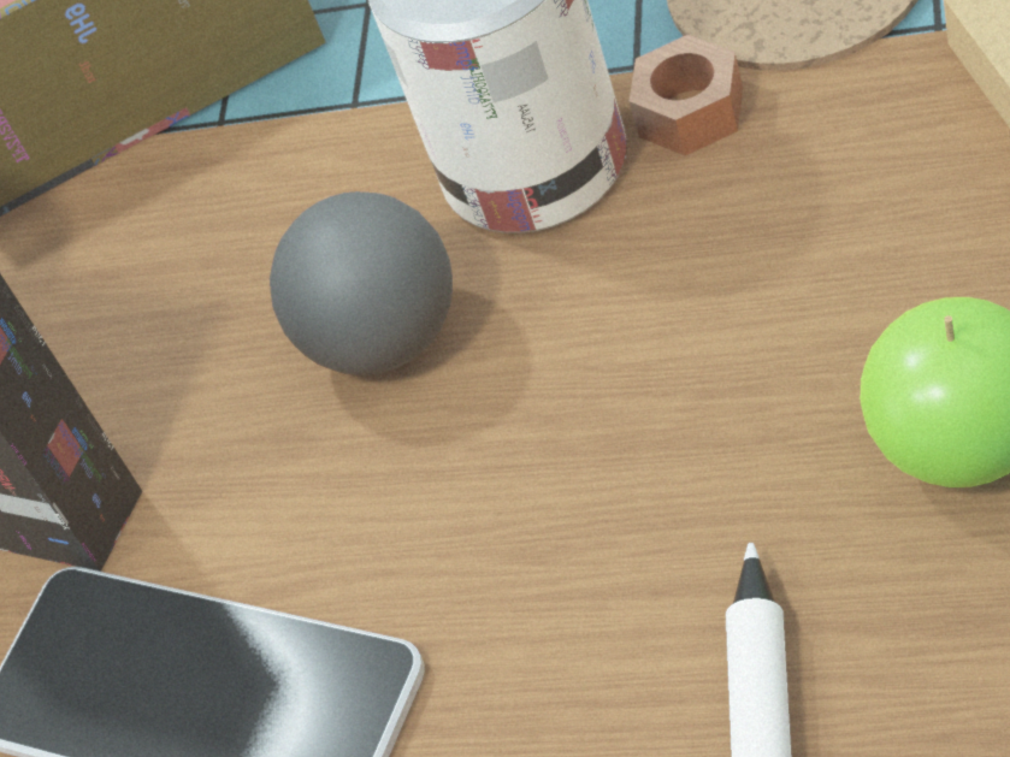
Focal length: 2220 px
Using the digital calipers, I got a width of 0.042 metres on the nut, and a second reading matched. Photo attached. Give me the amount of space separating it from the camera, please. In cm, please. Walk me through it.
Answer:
Actual size = 4.2 cm (as stated)
Opposite edges: (632, 110), (740, 80)
Size in the image = √((740 − 632)² + (110 − 80)²) = 112 px
Distance = focal length × actual size ÷ size in the image = 2220 × 4.2 ÷ 112 = 83.2 cm
